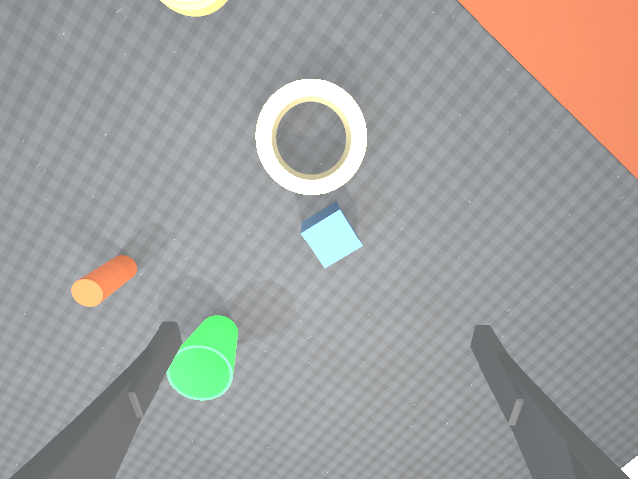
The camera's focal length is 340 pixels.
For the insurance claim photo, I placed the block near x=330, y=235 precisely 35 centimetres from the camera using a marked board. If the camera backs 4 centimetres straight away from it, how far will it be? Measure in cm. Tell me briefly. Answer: That comes to 39 centimetres.
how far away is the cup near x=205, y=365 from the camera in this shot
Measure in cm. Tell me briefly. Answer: The depth is 40.7 centimetres.
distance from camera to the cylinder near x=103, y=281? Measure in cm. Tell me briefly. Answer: That's 34.3 centimetres.
